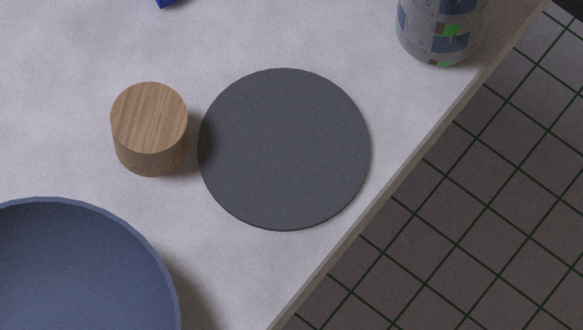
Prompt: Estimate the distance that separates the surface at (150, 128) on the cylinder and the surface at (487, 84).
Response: 1.02m

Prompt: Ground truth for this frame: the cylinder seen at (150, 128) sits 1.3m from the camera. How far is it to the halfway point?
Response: 0.65m

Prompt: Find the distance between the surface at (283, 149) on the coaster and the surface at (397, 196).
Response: 0.97m

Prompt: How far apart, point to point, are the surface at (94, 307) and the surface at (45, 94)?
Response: 0.14m

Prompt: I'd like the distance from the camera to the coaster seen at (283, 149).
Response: 1.34m

